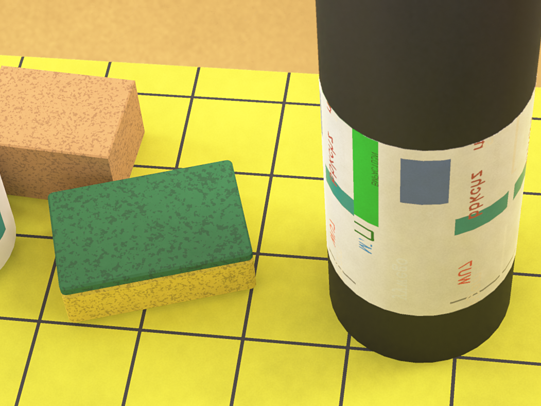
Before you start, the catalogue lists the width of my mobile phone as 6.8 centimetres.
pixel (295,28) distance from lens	196.8 centimetres
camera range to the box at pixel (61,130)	75.2 centimetres
